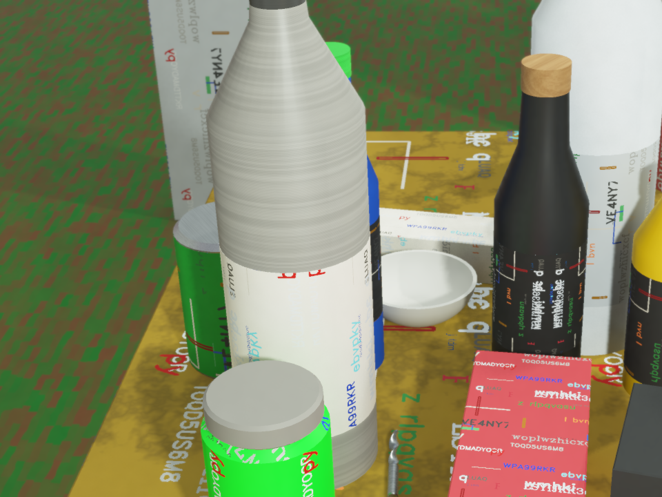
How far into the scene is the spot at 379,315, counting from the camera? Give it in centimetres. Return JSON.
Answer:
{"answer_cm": 83.8}
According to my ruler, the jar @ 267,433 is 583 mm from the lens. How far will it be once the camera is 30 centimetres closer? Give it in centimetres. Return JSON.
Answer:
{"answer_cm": 28.3}
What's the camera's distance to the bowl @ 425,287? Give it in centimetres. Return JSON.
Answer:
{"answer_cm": 89.7}
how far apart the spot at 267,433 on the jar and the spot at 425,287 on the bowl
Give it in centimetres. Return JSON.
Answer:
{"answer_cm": 33.5}
